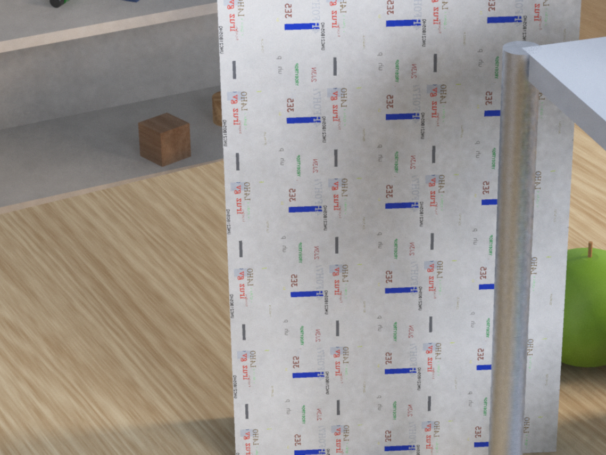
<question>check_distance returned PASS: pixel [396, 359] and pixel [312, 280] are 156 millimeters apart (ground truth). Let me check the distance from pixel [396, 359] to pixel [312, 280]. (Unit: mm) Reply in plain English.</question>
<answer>156 millimeters</answer>
